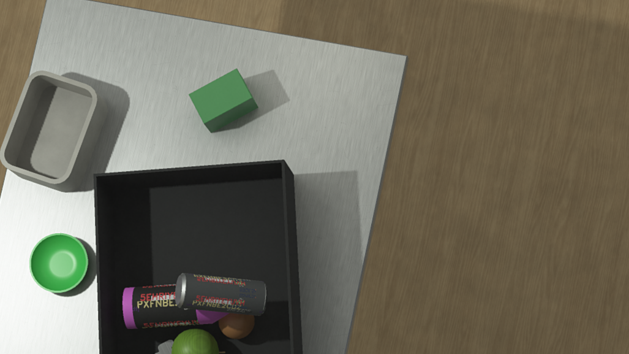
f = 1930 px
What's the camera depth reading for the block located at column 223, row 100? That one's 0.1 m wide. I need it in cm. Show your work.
Real size = 10.0 cm, as given
Opposite edges: (199, 114), (247, 87)
Apparent size = sqrt((247 - 199)**2 + (114 - 87)**2) = 55 px
Distance = focal length * real size / apparent size = 1930 * 10.0 / 55 = 350.9 cm
